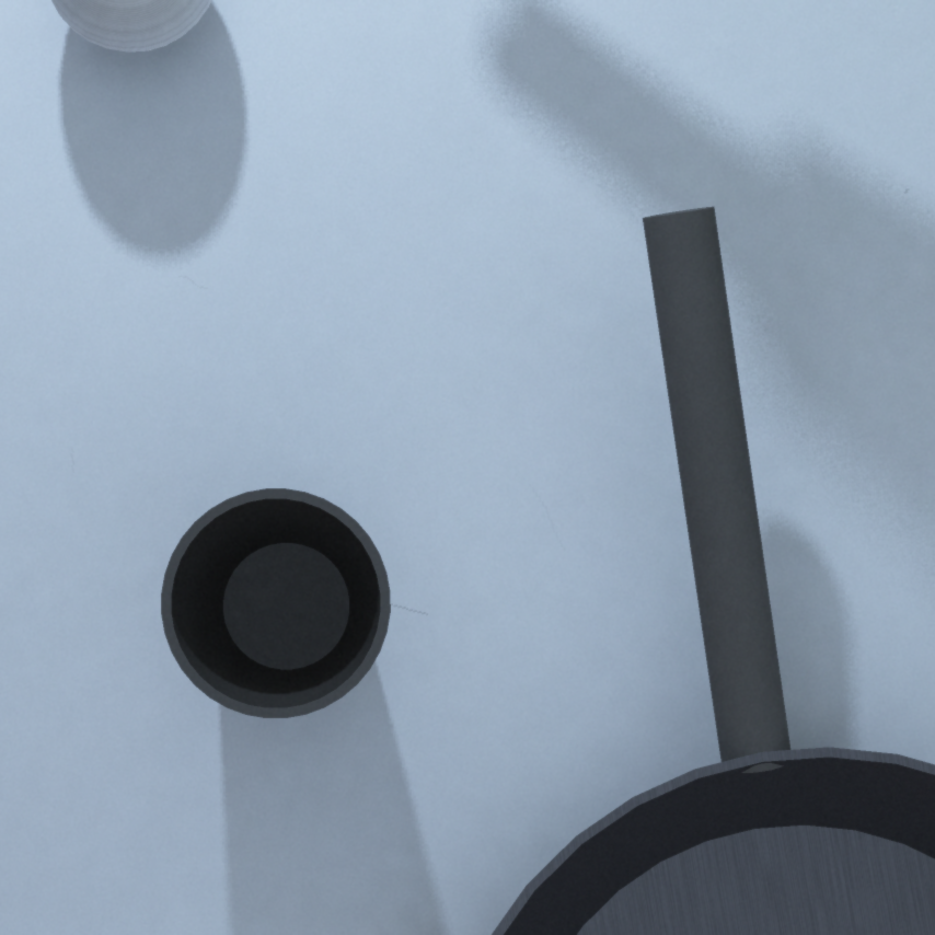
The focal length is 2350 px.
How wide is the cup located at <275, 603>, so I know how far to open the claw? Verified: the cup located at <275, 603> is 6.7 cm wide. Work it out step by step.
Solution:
Physical span ≈ 6.7 cm (as stated)
There's nothing to calculate: the width is 6.7 cm.
